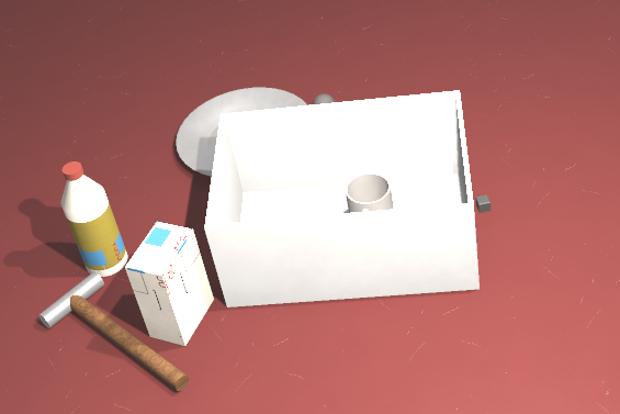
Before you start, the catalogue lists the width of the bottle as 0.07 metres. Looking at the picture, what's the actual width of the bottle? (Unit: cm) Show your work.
Physical span ≈ 7.0 cm, as given
So the width is 7.0 cm.
